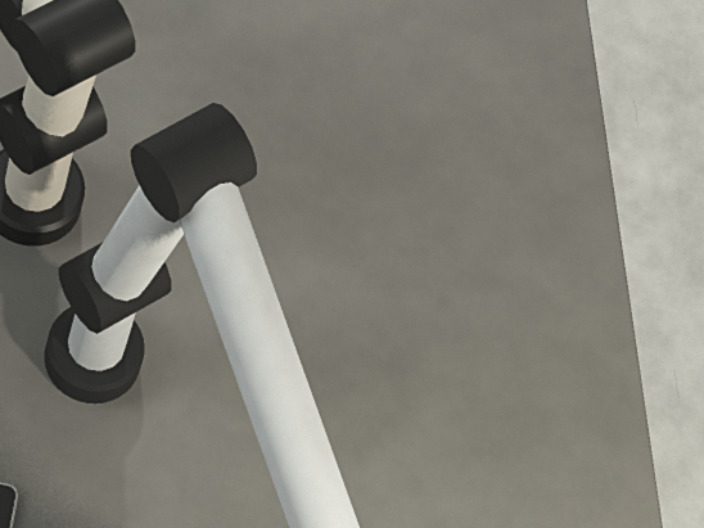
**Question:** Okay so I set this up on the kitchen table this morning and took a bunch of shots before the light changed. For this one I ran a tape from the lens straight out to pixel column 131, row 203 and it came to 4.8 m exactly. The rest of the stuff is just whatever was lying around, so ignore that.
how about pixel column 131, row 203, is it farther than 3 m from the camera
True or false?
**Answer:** true

